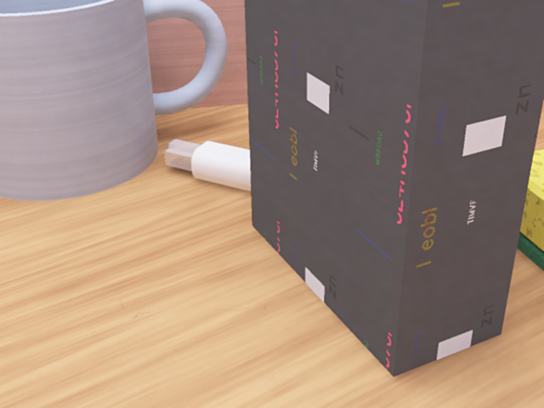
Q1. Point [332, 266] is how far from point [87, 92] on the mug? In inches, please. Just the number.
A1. 4.9

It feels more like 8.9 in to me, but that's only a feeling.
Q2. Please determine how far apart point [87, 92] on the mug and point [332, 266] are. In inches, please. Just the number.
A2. 4.9

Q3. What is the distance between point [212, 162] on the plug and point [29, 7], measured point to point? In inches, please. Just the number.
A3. 4.7

